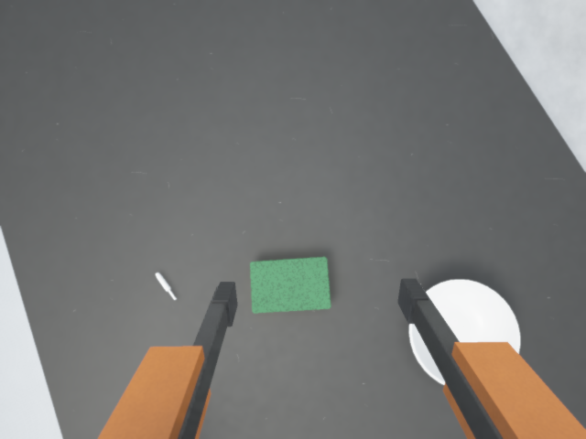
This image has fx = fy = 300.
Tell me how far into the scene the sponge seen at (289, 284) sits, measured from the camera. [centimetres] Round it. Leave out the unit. 42
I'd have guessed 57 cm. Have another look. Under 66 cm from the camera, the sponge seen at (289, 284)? yes
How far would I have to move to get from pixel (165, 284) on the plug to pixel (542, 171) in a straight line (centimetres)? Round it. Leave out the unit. 60
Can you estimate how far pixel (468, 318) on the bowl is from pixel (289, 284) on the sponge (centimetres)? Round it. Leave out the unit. 26
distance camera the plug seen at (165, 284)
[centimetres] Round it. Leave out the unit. 45
